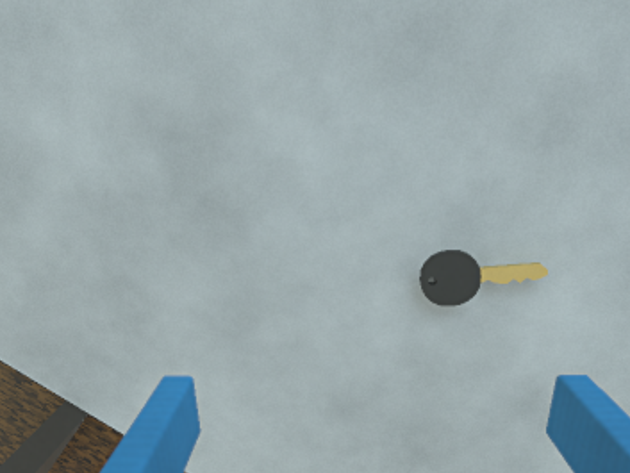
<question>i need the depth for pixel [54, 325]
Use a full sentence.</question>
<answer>Pixel [54, 325] is at a depth of 8.3 inches.</answer>
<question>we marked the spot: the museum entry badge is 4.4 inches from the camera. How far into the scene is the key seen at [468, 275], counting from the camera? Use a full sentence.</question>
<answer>The key seen at [468, 275] has a depth from the camera of 7 inches.</answer>
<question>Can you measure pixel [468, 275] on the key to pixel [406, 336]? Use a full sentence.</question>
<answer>The segment joining pixel [468, 275] on the key and pixel [406, 336] has a length of 1.6 inches.</answer>
